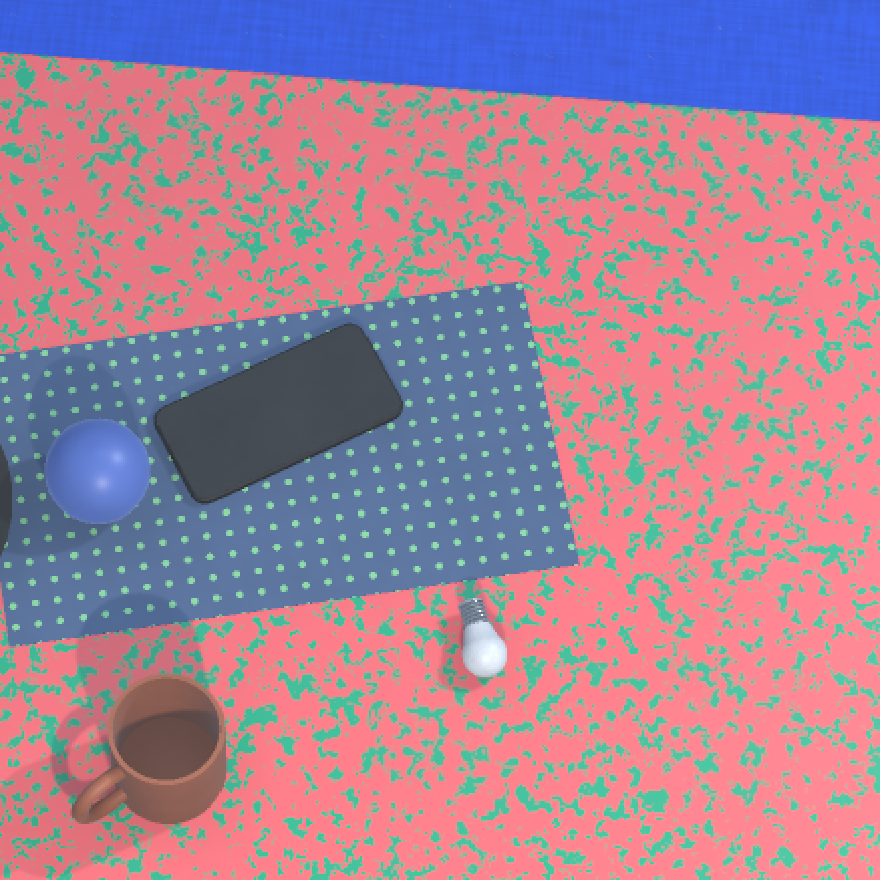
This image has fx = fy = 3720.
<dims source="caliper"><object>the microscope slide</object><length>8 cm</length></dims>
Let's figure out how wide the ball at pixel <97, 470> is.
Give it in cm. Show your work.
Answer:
Depth ~ 234.1 cm
Opposite edges: (45, 471), (150, 471)
Size in the image = 150 - 45 = 105 px
Real size = depth * size in the image / focal length = 234.1 * 105 / 3720 = 6.6 cm
